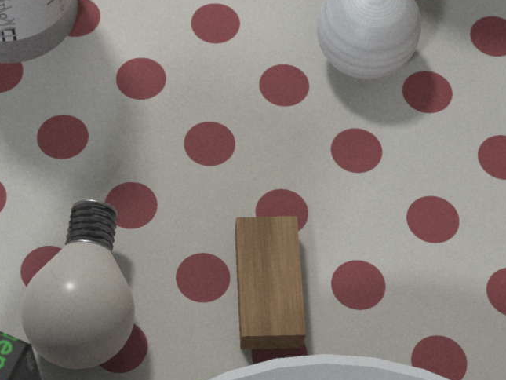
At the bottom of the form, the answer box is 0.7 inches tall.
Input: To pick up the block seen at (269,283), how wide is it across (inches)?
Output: About 0.9 inches.
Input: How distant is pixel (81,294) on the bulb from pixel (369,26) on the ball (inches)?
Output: About 5.8 inches.
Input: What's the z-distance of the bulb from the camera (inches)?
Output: About 16 inches.
